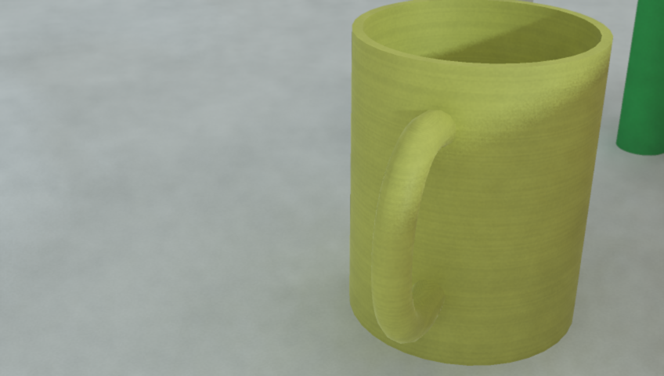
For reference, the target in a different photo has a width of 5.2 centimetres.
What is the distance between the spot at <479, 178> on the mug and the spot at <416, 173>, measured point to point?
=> My estimate is 3.2 centimetres.
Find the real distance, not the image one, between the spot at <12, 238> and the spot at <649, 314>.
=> Somewhere around 22.4 centimetres.
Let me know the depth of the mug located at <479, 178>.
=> I'd estimate 22.7 centimetres.
